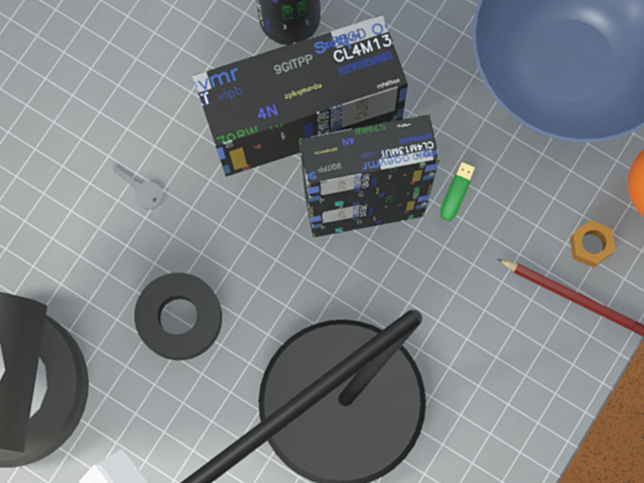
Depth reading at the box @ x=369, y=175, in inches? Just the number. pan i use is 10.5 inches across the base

36.7

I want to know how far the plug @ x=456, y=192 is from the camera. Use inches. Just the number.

43.1

